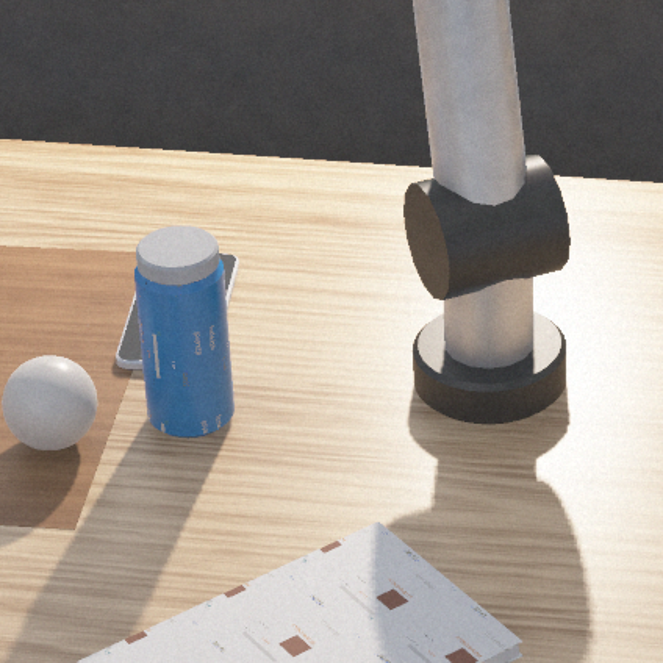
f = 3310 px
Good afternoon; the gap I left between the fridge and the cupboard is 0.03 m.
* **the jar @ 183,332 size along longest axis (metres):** 0.15
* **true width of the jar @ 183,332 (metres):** 0.06
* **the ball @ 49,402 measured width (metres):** 0.07
